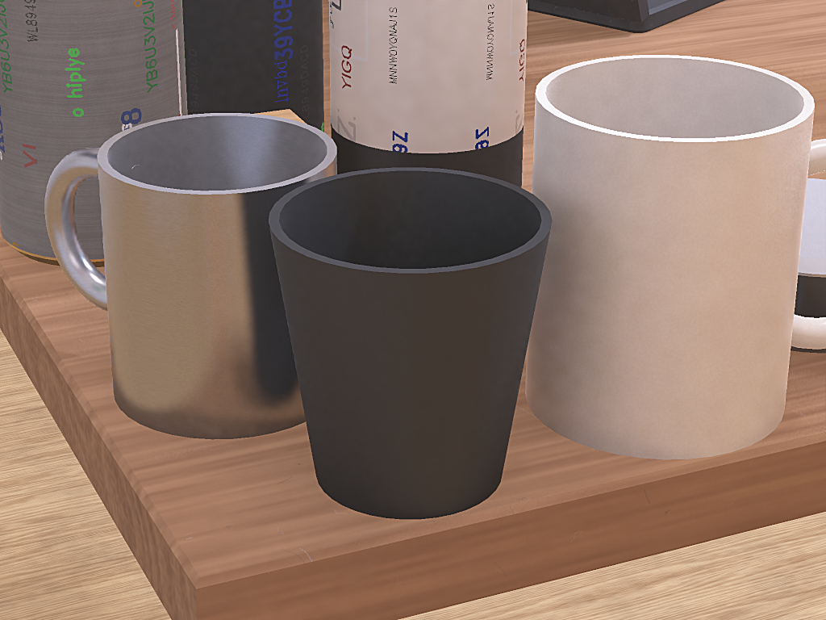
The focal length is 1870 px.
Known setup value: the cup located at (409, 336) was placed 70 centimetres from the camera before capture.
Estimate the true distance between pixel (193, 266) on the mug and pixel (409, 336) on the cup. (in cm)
11.9 centimetres

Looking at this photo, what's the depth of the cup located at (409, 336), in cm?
70 centimetres

